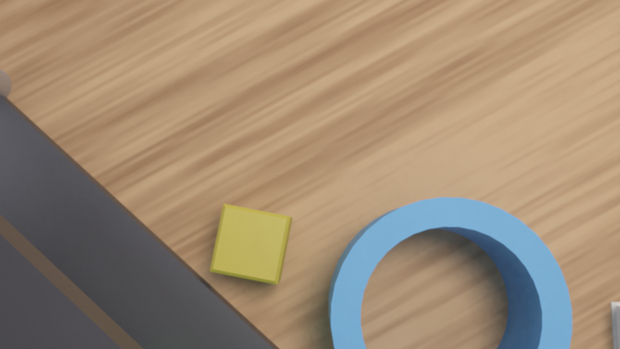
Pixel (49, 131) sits 32.9 centimetres from the camera.
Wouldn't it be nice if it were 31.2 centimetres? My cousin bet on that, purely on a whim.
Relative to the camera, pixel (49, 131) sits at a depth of 32.9 centimetres.
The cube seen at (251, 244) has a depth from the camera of 29.2 centimetres.
